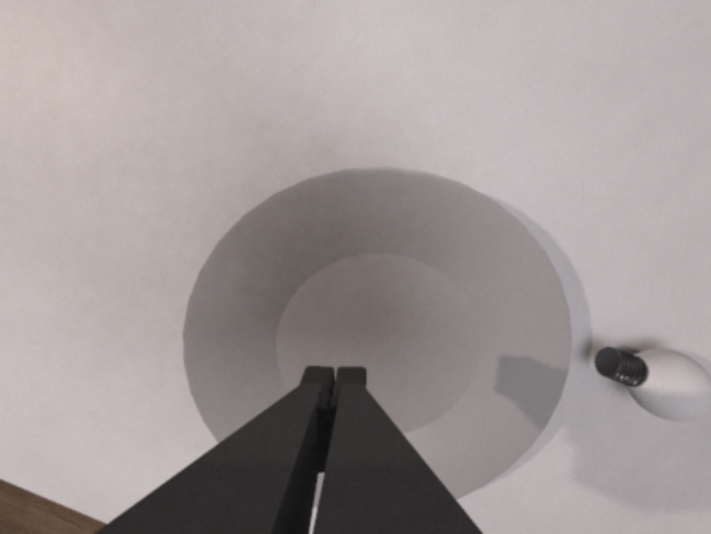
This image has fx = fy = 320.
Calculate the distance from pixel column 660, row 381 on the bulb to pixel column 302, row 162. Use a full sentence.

Between pixel column 660, row 381 on the bulb and pixel column 302, row 162, the distance is 21.4 cm.

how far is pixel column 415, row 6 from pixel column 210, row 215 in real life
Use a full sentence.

The distance from pixel column 210, row 215 to pixel column 415, row 6 is 14.2 cm.

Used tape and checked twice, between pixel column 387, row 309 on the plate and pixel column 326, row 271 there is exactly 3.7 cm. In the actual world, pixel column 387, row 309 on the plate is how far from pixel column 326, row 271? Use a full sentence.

Measured in 3D, the distance from pixel column 387, row 309 on the plate to pixel column 326, row 271 is 3.7 cm.

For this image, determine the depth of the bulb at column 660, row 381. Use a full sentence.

Relative to the camera, the bulb at column 660, row 381 sits at a depth of 14.3 cm.

